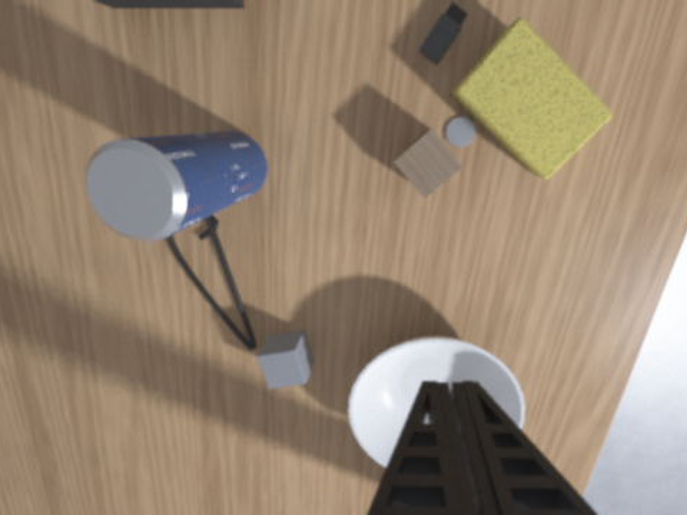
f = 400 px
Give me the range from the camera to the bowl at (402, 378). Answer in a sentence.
The camera is 37.6 cm from the bowl at (402, 378).

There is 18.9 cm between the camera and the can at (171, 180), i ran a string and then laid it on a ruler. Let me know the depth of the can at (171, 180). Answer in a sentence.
No need to estimate: it's 18.9 cm.

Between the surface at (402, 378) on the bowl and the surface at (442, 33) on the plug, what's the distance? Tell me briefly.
26.9 cm

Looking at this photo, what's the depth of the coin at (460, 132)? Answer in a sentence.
That's 27.2 cm.

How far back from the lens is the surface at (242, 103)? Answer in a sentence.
The depth is 29.2 cm.

